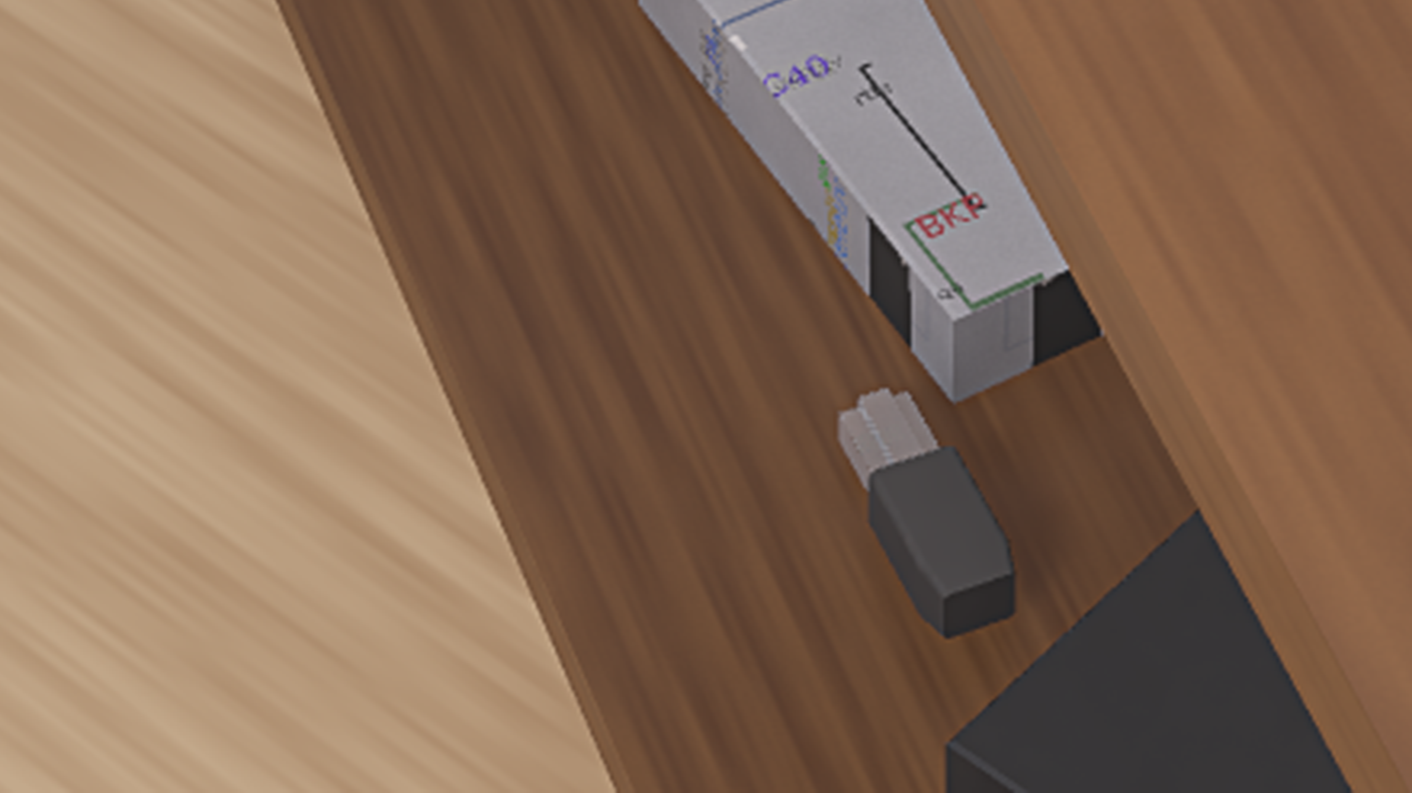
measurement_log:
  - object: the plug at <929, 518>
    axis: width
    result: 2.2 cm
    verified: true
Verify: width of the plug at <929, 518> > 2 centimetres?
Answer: yes
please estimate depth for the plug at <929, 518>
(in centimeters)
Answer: roughly 109.8 centimetres
